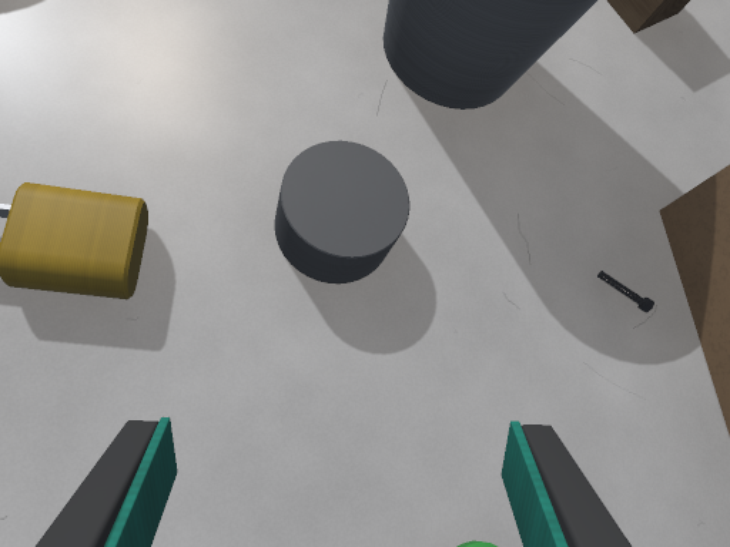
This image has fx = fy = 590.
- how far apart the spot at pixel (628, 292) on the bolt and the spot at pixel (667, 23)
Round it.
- 0.14 metres
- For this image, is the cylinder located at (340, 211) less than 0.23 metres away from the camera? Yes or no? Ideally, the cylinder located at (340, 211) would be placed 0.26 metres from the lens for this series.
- yes
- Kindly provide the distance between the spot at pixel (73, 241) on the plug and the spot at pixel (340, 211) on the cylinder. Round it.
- 0.07 metres
